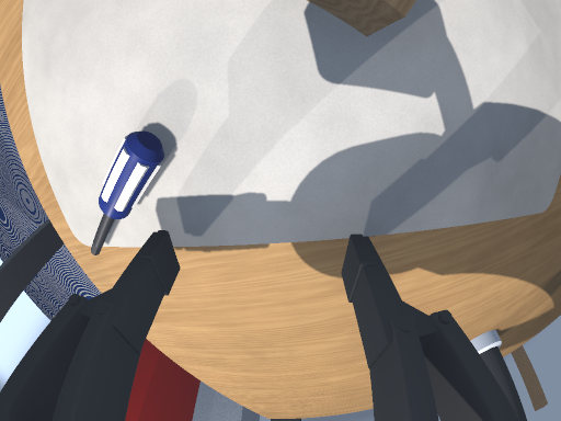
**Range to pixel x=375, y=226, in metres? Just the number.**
0.1

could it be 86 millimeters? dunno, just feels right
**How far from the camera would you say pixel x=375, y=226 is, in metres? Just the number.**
0.1

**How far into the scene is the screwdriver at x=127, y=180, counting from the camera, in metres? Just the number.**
0.073

